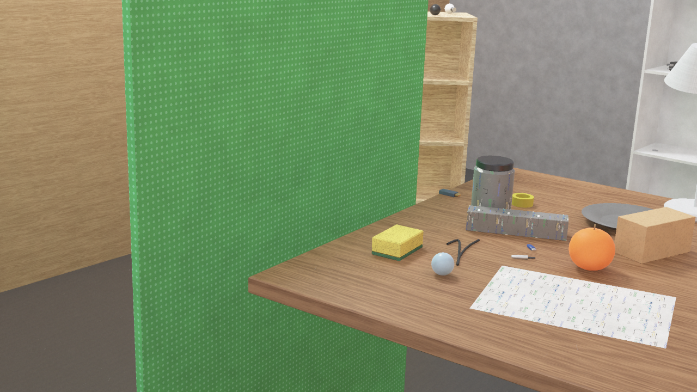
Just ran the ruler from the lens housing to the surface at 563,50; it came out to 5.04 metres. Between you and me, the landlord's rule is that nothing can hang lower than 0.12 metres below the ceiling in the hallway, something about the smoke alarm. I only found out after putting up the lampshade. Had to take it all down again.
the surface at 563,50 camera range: 5.04 metres
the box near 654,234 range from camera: 1.6 metres
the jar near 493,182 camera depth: 1.76 metres
